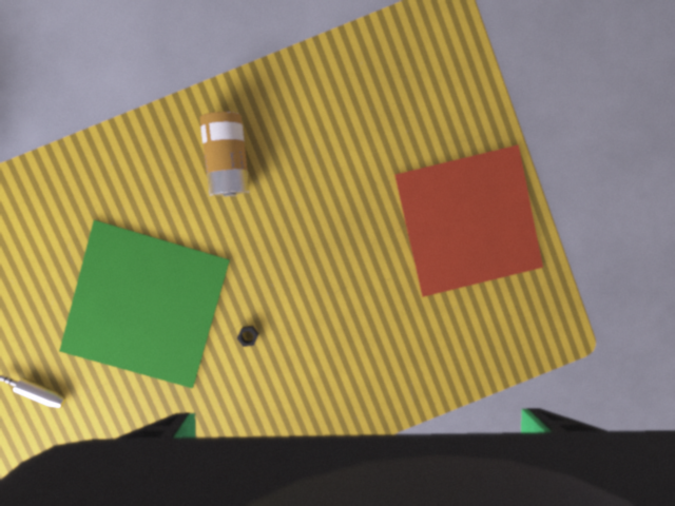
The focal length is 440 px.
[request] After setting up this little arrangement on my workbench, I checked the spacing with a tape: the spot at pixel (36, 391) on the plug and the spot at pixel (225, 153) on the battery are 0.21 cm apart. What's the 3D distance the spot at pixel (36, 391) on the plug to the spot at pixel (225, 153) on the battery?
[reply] 0.21 cm can't be right. It looks like about 0.208 meters.
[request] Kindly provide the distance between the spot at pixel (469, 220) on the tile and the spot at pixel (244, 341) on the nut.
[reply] Roughly 0.178 meters.
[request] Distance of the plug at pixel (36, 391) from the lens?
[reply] Roughly 0.3 meters.
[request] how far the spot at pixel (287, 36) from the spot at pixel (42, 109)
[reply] Roughly 0.171 meters.
